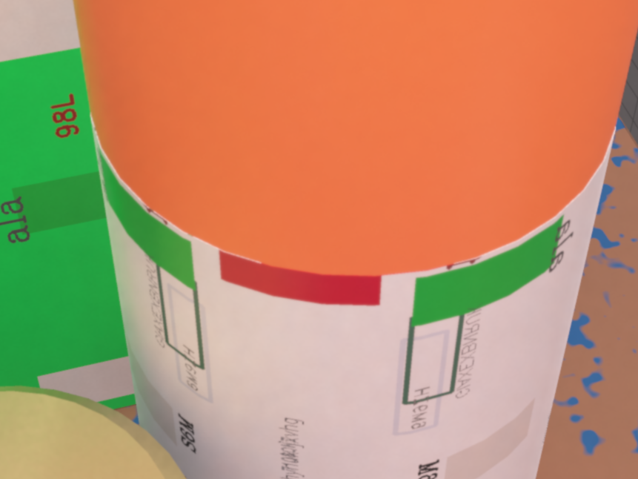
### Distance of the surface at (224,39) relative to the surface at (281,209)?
0.029 m

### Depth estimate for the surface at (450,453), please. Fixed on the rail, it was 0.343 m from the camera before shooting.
0.343 m

